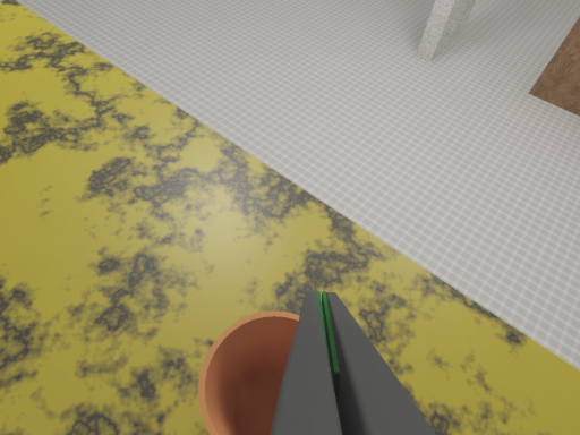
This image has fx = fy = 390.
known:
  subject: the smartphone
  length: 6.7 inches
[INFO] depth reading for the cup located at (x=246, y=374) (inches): 9.5
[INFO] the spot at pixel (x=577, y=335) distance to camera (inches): 48.9
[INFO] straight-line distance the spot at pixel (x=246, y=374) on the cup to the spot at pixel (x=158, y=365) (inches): 2.5
